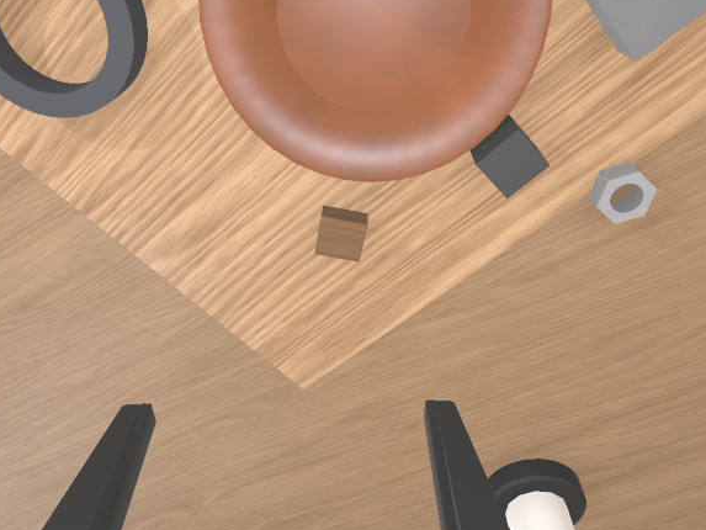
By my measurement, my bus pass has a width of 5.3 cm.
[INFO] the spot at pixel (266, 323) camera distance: 45.7 cm
